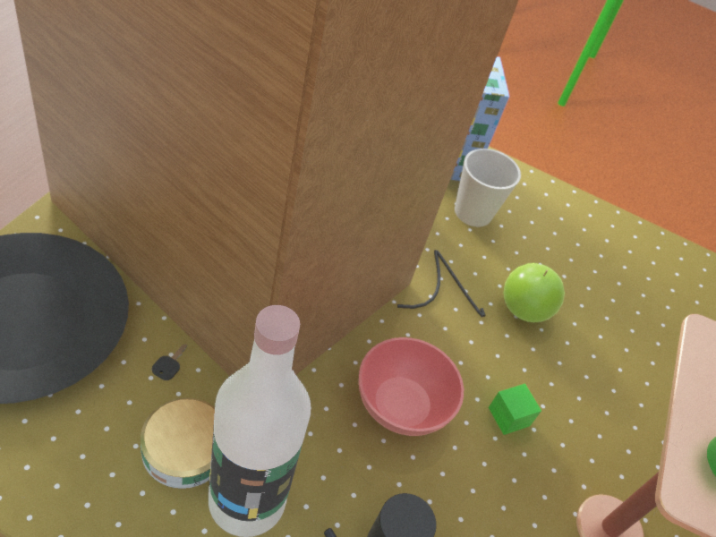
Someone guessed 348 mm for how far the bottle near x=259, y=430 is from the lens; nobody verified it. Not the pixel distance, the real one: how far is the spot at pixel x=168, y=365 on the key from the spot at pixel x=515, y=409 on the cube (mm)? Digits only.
382

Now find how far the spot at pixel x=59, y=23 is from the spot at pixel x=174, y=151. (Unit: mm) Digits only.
167

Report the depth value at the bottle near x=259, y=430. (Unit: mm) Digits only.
555

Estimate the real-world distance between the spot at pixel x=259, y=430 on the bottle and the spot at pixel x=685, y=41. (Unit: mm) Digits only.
2996

